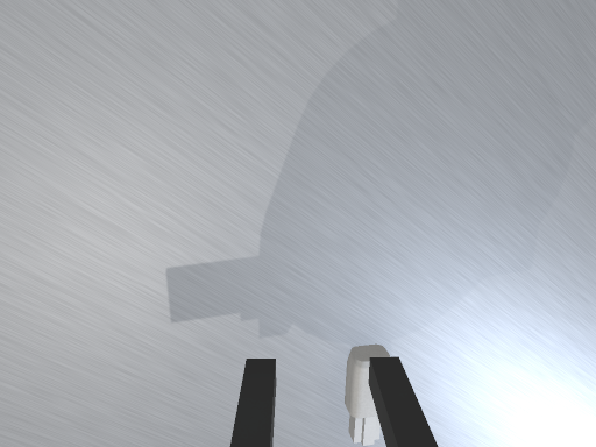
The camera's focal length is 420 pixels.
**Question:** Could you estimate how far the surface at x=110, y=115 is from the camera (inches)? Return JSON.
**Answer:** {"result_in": 5.2}

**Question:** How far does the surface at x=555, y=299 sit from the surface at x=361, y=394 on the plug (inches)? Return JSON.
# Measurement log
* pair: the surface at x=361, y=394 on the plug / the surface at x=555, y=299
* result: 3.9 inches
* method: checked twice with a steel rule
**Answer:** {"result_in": 3.9}

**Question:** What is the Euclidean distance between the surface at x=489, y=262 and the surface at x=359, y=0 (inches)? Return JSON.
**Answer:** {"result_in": 4.5}

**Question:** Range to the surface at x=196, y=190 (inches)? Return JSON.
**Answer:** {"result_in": 5.5}

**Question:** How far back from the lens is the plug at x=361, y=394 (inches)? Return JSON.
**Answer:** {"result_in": 6.4}

